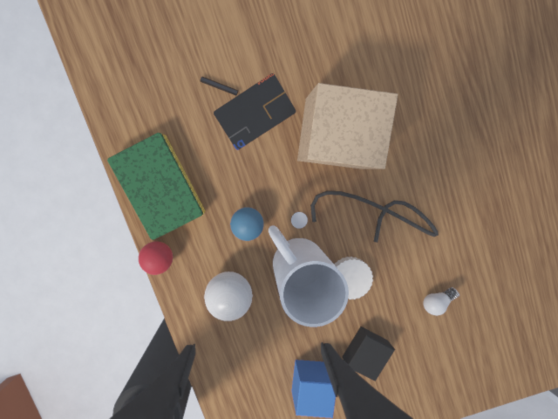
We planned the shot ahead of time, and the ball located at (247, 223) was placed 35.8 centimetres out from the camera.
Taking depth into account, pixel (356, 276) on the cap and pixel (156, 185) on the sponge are 26.6 centimetres apart.
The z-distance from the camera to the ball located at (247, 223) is 35.8 centimetres.
